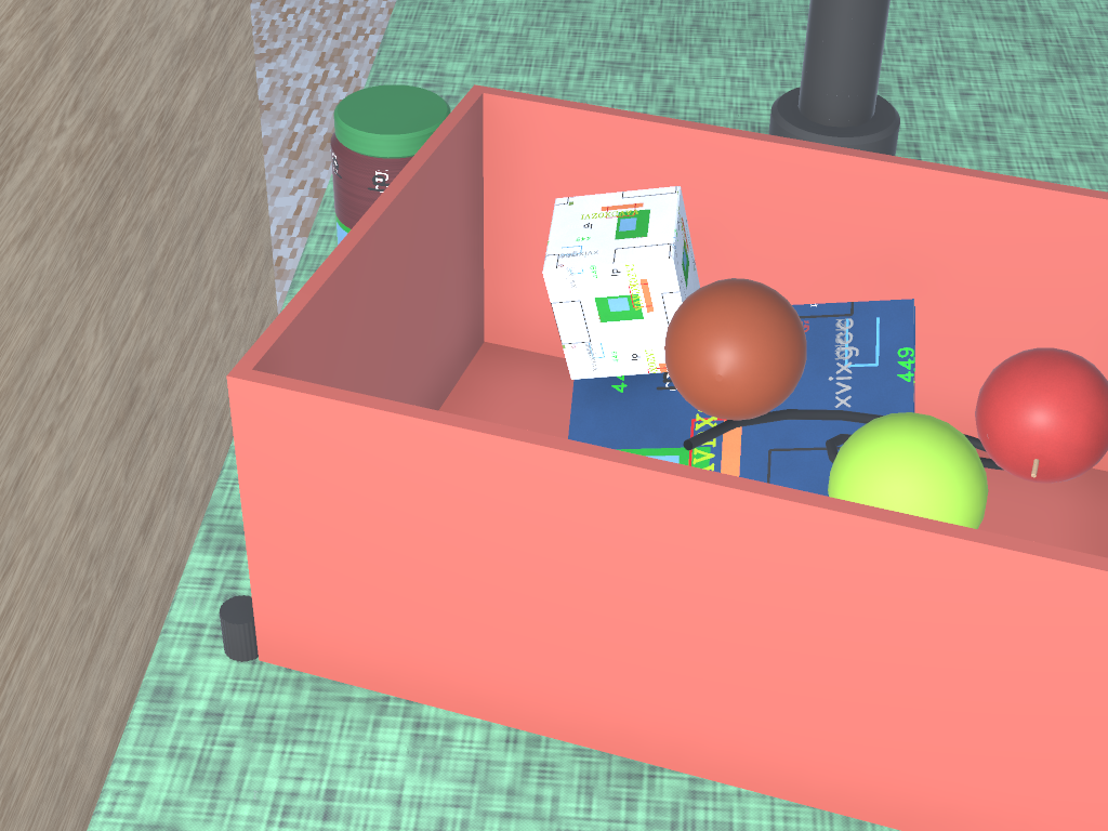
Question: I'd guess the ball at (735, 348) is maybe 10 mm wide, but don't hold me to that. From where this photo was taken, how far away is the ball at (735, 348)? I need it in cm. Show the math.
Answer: Actual size ≈ 6.5 cm
Endpoints: (672, 317), (798, 380)
Size in the image = sqrt((798 - 672)^2 + (380 - 317)^2) = 141 px
Focal length ≈ 1750 px
Depth = focal length * actual size / size in the image = 1750 * 6.5 / 141 = 80.7 cm
